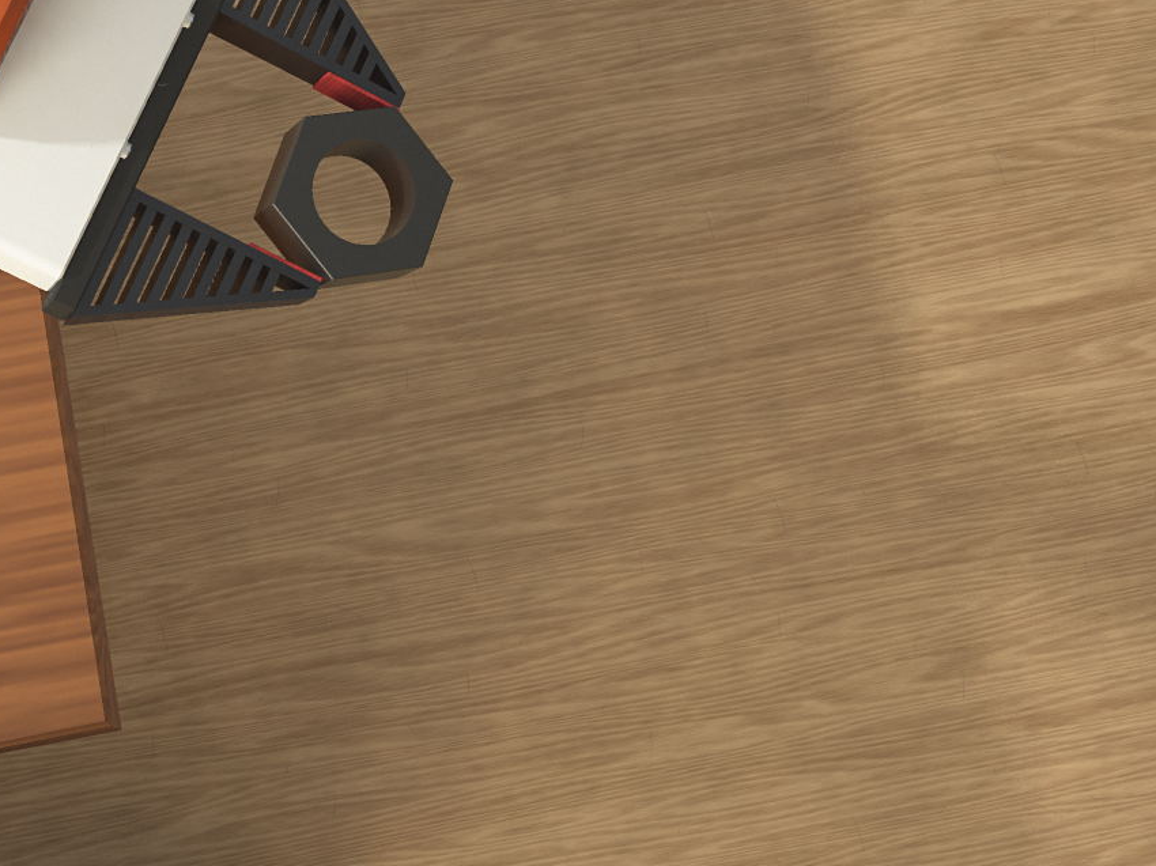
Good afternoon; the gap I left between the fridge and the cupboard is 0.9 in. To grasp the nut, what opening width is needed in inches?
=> 1.6
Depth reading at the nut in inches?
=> 18.3
